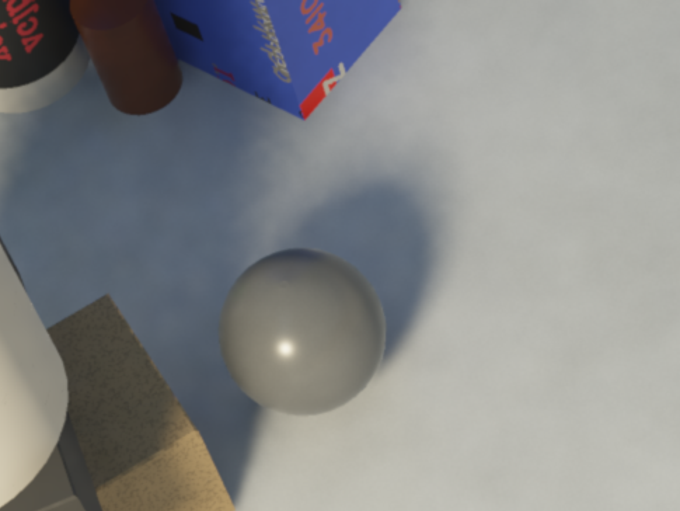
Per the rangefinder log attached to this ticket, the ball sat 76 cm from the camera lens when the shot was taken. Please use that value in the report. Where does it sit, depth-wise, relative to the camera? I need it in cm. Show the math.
Depth ≈ 76.0 cm (your figure)
There's nothing to calculate: the depth is 76.0 cm.
